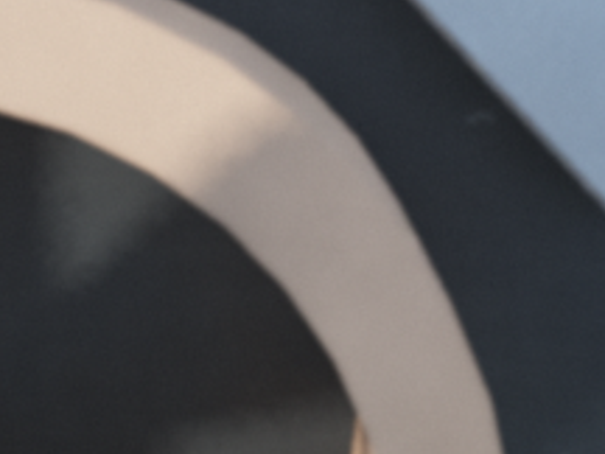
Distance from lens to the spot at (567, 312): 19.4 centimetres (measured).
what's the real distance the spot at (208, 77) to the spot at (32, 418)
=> Straight line: 8.5 centimetres.
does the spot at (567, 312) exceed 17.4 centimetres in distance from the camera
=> yes
